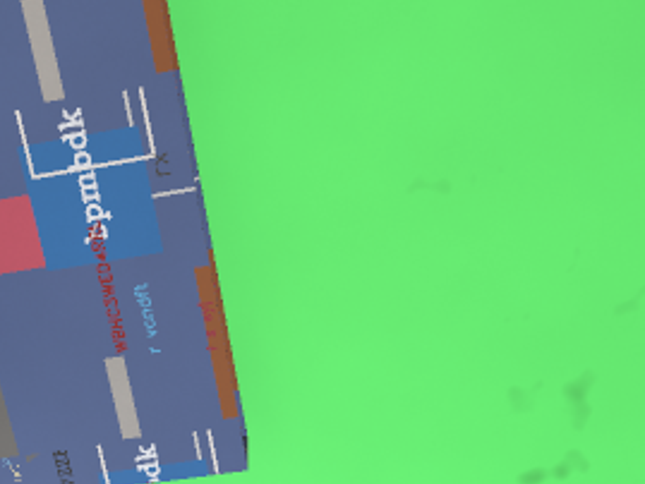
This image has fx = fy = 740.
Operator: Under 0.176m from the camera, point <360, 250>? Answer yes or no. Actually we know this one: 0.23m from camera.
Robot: No
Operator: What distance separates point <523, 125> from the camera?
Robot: That's 0.226m.
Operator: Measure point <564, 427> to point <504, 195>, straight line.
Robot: I get 0.08m.
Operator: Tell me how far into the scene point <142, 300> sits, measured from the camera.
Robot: The camera is 0.206m from point <142, 300>.
